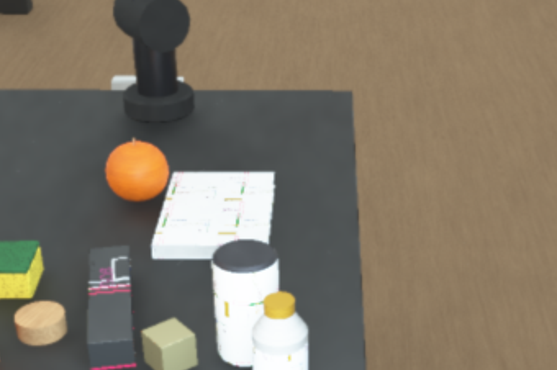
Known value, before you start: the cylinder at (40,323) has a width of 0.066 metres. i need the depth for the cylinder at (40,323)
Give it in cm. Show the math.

Physical size ≈ 6.6 cm, as given
Endpoints: (16, 328), (64, 318)
Size in pixels = sqrt((64 - 16)^2 + (328 - 318)^2) = 49 px
Focal length ≈ 1010 px
Distance = focal length * physical size / size in pixels = 1010 * 6.6 / 49 = 136.0 cm
